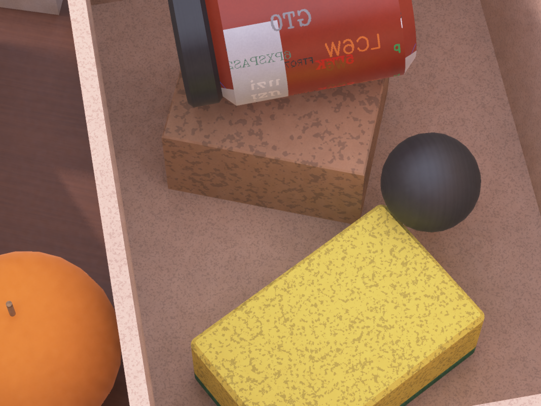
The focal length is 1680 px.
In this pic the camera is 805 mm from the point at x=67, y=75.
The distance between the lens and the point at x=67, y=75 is 805 mm.
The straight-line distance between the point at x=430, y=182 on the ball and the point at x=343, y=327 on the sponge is 70 mm.
